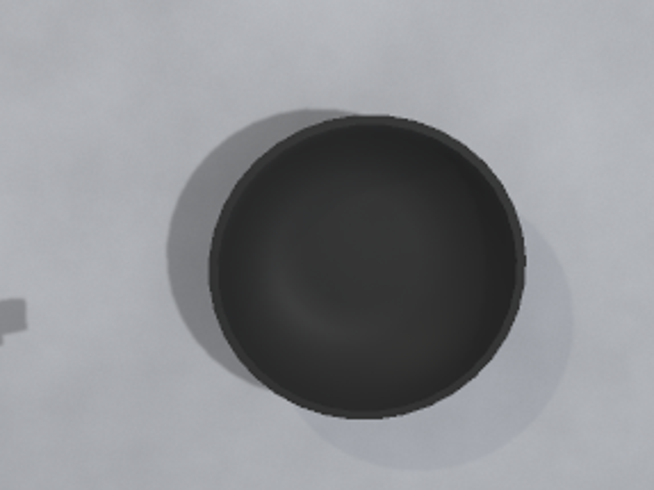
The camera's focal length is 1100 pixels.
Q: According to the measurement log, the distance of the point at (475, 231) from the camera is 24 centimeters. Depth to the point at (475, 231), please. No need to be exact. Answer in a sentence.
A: The z-distance from the camera to the point at (475, 231) is 24 centimeters.
